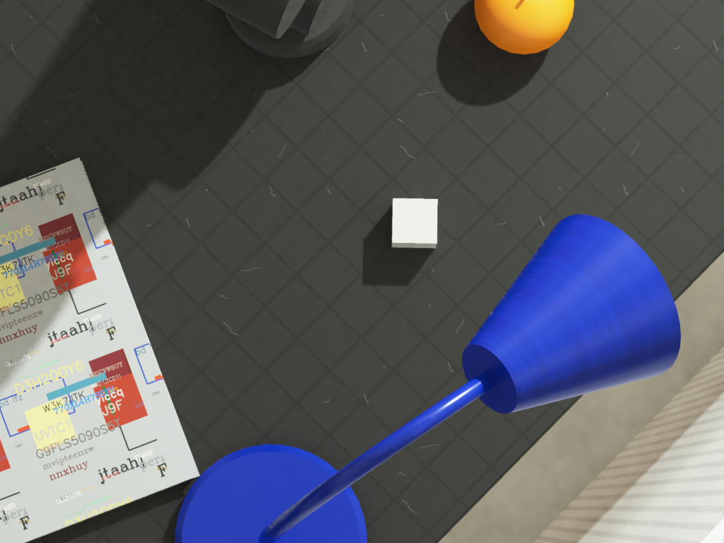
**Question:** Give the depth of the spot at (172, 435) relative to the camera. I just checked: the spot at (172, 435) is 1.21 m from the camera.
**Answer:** 1.21 m

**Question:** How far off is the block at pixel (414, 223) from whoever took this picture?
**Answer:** 1.21 m

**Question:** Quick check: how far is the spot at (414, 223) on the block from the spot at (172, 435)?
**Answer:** 0.16 m

